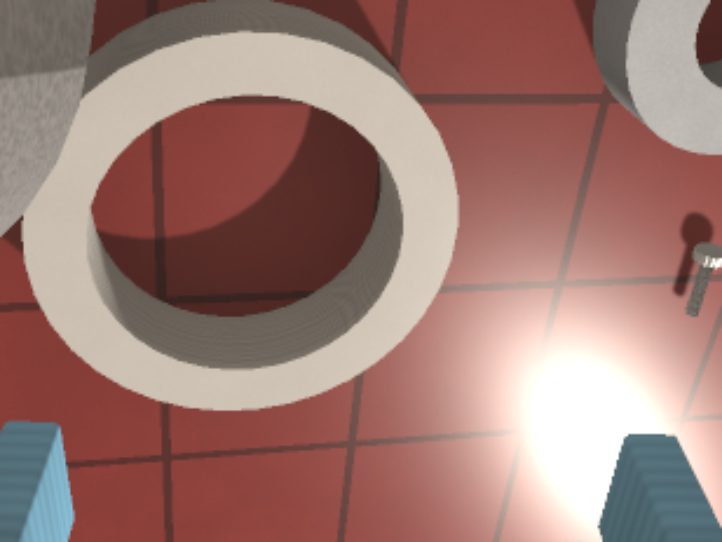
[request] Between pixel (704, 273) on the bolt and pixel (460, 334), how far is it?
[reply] About 7.5 centimetres apart.
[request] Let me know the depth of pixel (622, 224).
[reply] 26.8 centimetres or so.
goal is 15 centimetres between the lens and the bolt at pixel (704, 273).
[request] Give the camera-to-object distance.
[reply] It's roughly 27.6 centimetres from the lens.
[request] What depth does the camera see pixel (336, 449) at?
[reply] 29.3 centimetres or so.
